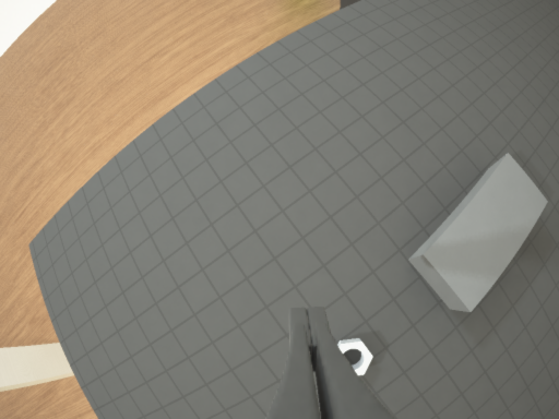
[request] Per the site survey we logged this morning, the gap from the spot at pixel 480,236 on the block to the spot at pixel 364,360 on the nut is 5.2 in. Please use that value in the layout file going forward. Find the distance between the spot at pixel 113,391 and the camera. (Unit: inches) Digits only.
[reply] 8.9
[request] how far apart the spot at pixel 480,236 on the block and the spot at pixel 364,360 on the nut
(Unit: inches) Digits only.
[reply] 5.2
